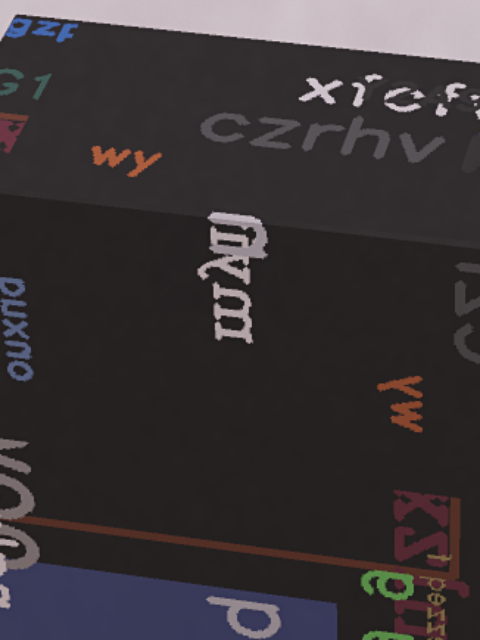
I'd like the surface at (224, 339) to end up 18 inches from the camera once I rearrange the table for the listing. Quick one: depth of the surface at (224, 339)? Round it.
approximately 22 inches
